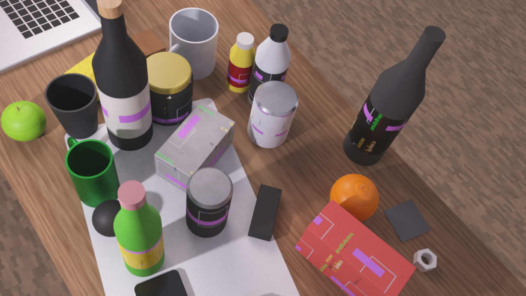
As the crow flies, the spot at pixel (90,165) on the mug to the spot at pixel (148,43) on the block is 286 mm.
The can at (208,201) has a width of 62 mm.
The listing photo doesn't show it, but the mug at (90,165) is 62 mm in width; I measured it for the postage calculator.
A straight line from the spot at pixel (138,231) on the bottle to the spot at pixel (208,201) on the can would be 113 mm long.
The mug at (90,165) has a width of 62 mm.
